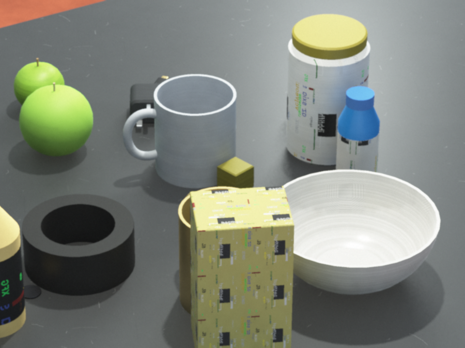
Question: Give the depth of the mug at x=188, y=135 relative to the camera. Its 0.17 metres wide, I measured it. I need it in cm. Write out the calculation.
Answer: True span ≈ 17.0 cm (as stated)
Opposite edges: (123, 130), (235, 131)
Span in the image = √((235 − 123)² + (131 − 130)²) = 112 px
Focal length ≈ 1790 px
Distance = focal length × true span ÷ span in the image = 1790 × 17.0 ÷ 112 = 271.7 cm
